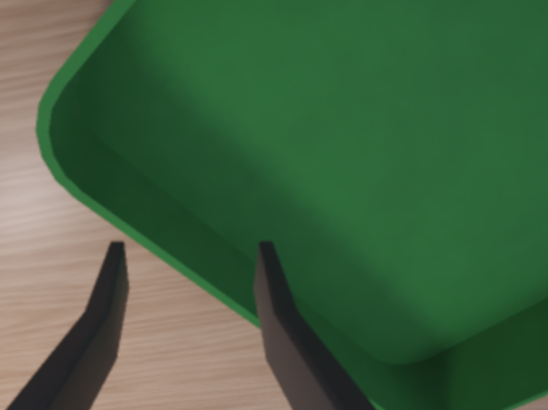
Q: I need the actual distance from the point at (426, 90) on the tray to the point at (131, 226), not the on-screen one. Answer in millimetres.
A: 147
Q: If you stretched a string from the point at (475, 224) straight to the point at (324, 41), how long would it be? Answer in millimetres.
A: 142
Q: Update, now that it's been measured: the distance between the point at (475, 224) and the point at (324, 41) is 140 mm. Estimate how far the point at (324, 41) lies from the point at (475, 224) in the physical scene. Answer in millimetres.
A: 140
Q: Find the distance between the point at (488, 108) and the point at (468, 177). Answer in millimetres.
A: 37
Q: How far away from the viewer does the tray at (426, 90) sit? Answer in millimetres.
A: 204
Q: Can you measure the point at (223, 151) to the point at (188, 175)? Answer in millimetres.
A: 22
